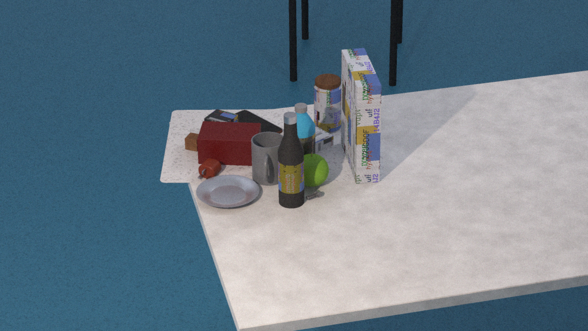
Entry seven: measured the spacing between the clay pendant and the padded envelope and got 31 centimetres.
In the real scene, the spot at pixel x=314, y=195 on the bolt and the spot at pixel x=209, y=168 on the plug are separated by 27 centimetres, point to point.
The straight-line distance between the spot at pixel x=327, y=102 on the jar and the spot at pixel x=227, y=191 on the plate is 38 centimetres.
